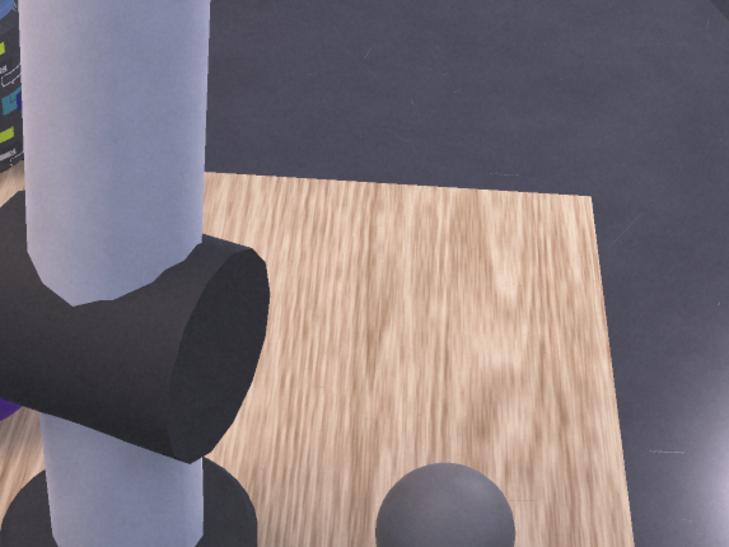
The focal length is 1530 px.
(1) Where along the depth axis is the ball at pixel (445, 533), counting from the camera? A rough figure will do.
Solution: That's 59 cm.
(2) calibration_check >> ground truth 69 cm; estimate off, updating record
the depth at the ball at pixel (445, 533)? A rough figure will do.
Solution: I'll go with the given 69 cm.
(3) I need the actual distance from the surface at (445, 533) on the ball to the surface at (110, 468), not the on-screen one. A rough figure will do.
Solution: 16 cm
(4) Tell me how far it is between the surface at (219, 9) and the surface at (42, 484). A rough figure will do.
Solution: It comes to 58 cm.
